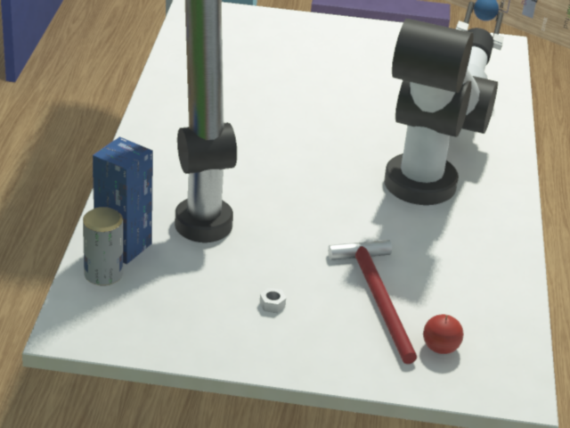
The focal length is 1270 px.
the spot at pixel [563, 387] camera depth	11 ft
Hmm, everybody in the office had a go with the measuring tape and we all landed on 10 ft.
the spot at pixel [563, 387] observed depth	10 ft
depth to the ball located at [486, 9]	8 ft
